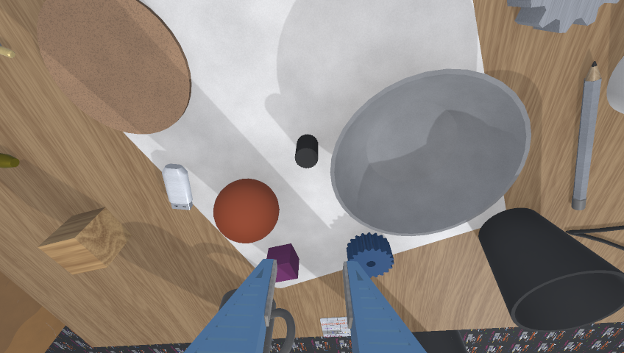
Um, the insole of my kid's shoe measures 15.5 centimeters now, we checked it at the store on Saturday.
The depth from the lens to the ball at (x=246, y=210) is 21.3 centimeters.
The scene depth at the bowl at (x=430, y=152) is 23.3 centimeters.
